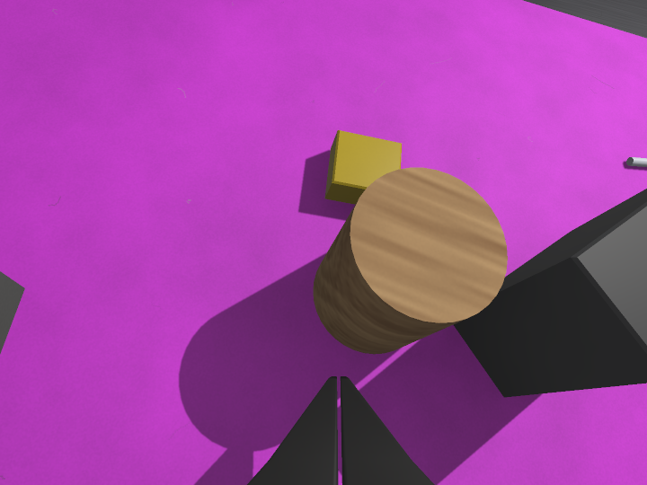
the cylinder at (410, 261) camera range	11.8cm
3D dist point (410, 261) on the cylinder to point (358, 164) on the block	6.5cm
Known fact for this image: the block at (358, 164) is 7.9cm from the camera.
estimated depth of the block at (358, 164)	7.9cm
